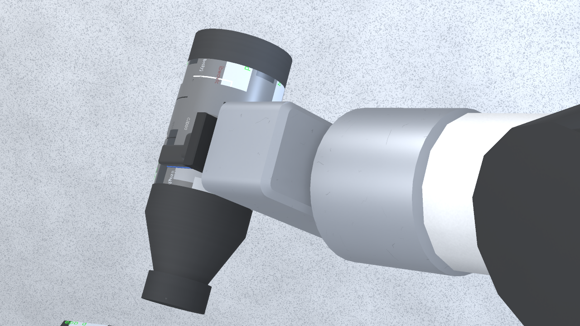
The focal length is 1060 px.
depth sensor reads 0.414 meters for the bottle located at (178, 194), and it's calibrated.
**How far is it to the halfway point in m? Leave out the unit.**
0.207

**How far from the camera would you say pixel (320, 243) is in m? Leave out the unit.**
0.94

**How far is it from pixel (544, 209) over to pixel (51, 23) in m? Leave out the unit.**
0.72

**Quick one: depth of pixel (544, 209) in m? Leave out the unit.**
0.283

